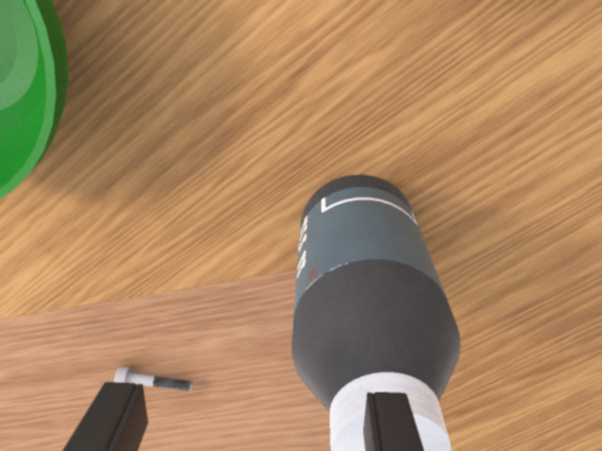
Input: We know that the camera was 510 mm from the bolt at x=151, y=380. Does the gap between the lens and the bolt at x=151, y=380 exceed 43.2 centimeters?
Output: yes
